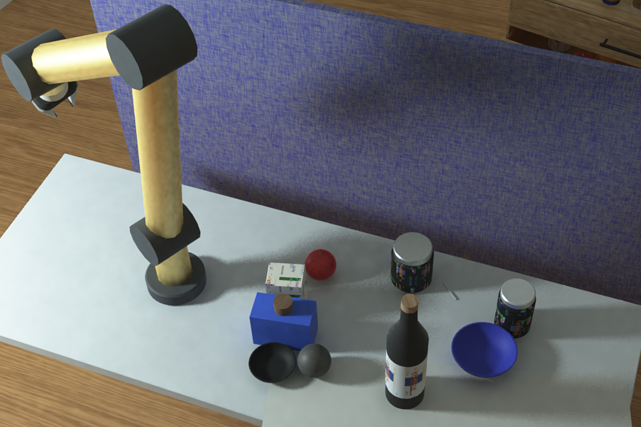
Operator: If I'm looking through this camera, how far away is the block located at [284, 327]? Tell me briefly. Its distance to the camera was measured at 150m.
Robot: I think there's been a mix-up: it looks like 1.95m, not 150m.
